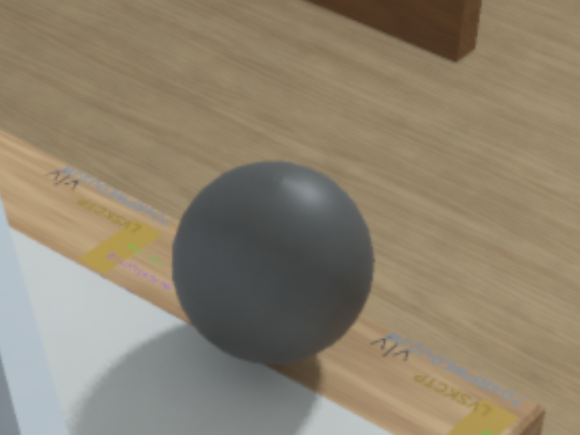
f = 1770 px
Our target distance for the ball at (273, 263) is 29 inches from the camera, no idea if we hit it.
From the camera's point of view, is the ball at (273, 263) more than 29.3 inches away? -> No.
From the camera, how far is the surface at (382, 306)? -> 71 inches.
